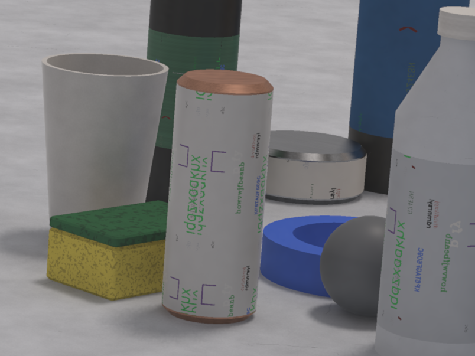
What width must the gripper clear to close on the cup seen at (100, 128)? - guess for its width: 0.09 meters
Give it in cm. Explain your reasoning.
Depth ≈ 152.2 cm
Opposite edges: (45, 138), (156, 133)
Size in the image = √((156 − 45)² + (138 − 133)²) = 111 px
Focal length ≈ 2520 px
True size = depth × size in the image / focal length = 152.2 × 111 / 2520 = 6.7 cm
